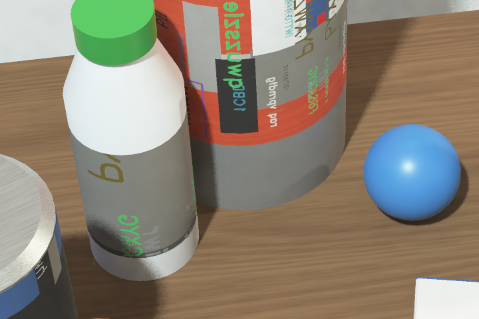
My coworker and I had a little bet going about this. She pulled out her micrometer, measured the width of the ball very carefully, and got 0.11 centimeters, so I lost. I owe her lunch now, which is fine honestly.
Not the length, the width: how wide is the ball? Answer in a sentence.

That 0.11 centimeters doesn't fit this picture. I'd estimate 3.9 centimeters.

